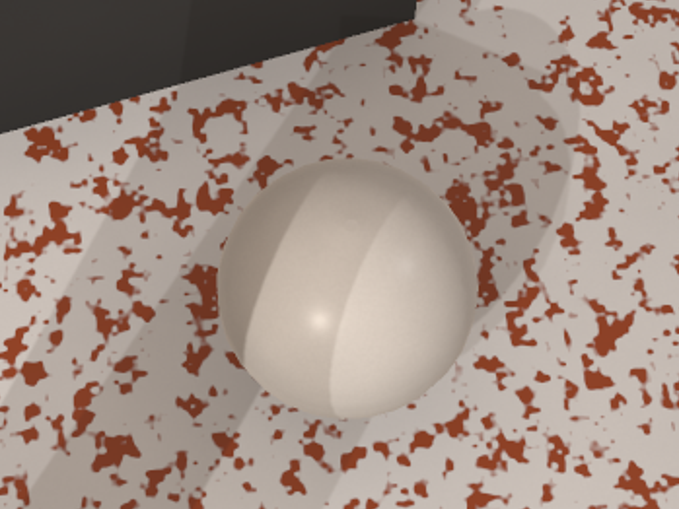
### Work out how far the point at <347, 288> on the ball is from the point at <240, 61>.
107 millimeters

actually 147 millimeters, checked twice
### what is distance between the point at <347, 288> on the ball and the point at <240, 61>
147 millimeters

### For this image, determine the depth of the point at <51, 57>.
488 millimeters

